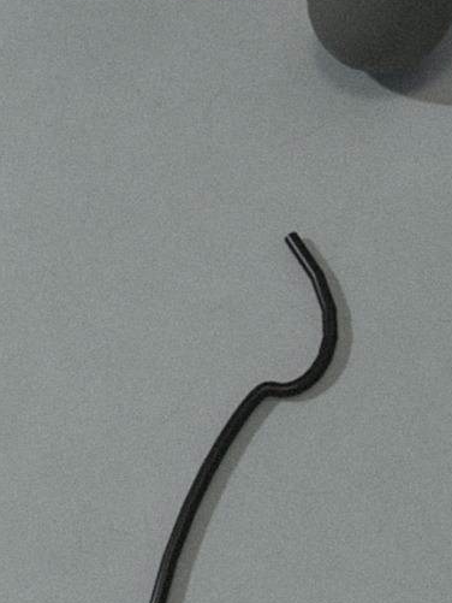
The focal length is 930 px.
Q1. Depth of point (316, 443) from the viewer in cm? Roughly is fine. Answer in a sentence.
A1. Point (316, 443) sits about 32cm away.

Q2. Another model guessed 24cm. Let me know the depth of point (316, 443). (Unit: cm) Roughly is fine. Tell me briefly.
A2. Roughly 32cm.

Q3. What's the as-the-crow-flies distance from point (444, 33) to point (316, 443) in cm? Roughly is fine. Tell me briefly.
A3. Roughly 16cm in a straight line.

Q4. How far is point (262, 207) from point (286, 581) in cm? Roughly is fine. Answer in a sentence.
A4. I get 14cm.

